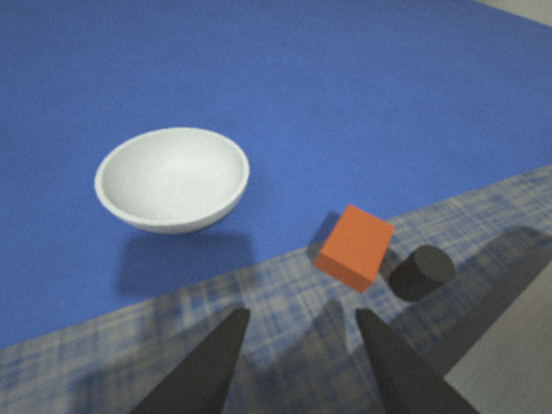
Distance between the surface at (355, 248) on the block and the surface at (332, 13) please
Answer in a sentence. Measured point to point, the surface at (355, 248) on the block and the surface at (332, 13) are 60.5 centimetres apart.
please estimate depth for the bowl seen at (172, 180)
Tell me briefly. The bowl seen at (172, 180) sits 18 centimetres from the camera.
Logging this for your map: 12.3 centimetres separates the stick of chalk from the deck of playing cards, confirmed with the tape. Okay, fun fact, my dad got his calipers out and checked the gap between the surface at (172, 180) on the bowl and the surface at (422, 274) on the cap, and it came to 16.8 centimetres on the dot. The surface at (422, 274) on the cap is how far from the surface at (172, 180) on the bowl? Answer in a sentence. In the real scene, the surface at (172, 180) on the bowl and the surface at (422, 274) on the cap are separated by 16.8 centimetres, point to point.
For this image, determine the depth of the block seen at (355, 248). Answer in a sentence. Relative to the camera, the block seen at (355, 248) sits at a depth of 13.1 centimetres.
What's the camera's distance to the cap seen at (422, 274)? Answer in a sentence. The cap seen at (422, 274) has a depth from the camera of 11.2 centimetres.
